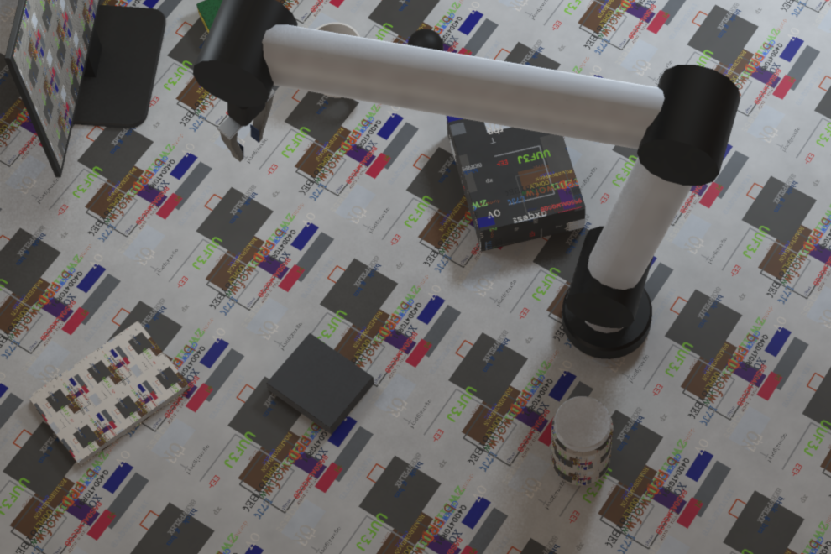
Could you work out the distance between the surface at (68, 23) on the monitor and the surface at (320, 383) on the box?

In the real scene, the surface at (68, 23) on the monitor and the surface at (320, 383) on the box are separated by 0.64 metres, point to point.

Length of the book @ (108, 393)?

Along its longest axis, the book @ (108, 393) measures 0.19 metres.

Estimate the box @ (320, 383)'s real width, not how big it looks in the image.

The span of the box @ (320, 383) from edge to edge is 0.12 metres.

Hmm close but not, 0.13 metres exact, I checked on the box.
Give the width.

The width across the box @ (320, 383) works out to 0.13 metres.

